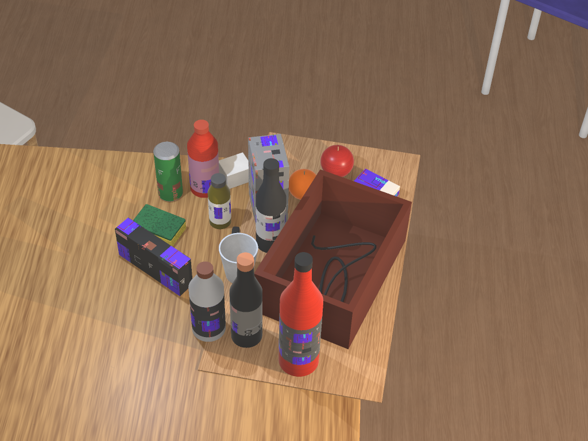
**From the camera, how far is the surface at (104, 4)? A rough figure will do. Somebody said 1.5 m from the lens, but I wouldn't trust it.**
4 m

